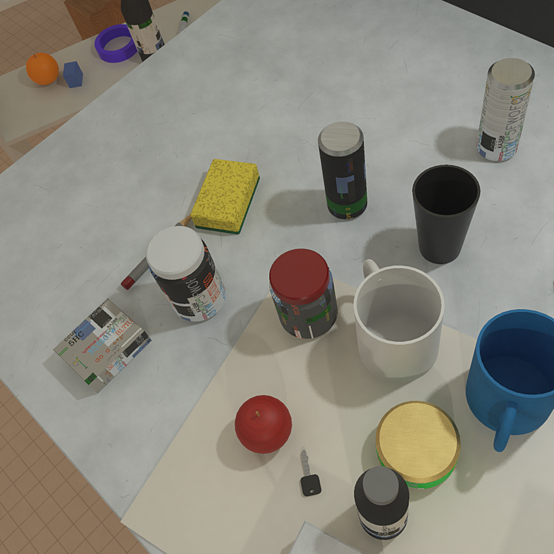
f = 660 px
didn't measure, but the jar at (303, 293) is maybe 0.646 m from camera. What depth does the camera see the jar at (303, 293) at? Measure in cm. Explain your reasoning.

Actual size ≈ 6.9 cm
Edge pixels: (273, 301), (334, 286)
Size in the image = √((334 - 273)² + (301 - 286)²) = 63 px
Distance = focal length × actual size / size in the image = 660 × 6.9 / 63 = 72.3 cm
